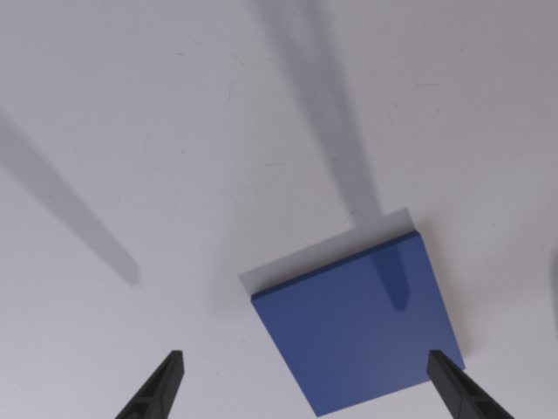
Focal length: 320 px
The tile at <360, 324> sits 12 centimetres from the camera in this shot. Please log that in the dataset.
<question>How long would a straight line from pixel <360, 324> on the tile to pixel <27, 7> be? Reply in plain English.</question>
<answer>14.4 centimetres</answer>
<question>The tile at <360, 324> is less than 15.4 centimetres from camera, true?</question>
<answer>Yes.</answer>
